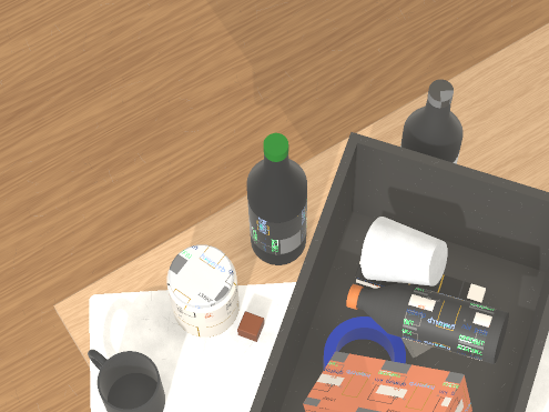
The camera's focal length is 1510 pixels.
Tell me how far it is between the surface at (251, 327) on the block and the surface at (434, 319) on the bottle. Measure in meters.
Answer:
0.27
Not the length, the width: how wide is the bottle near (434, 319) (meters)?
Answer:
0.07
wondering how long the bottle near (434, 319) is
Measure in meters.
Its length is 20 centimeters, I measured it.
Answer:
0.2
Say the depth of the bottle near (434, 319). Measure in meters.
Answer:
1.85
